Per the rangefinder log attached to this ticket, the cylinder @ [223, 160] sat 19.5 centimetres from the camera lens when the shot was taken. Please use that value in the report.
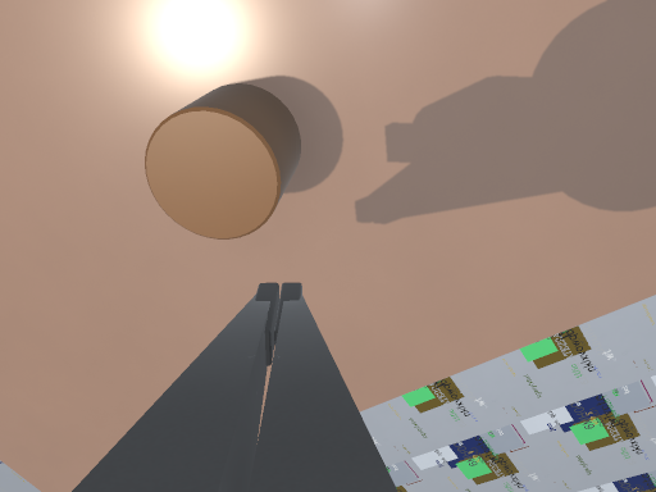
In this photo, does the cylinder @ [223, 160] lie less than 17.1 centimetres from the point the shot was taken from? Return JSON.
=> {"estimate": false}
